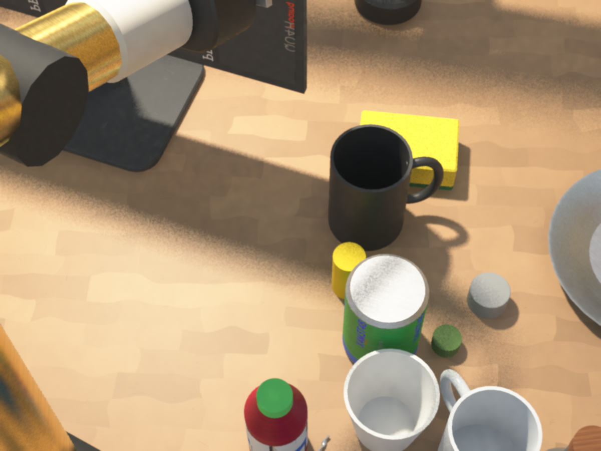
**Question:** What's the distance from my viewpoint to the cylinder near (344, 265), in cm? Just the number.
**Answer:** 95.9

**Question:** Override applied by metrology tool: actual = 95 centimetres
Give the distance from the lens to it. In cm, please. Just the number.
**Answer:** 95

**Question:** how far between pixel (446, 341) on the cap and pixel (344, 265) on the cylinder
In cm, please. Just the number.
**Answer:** 12.1

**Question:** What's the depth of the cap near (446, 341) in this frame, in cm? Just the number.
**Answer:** 95.7

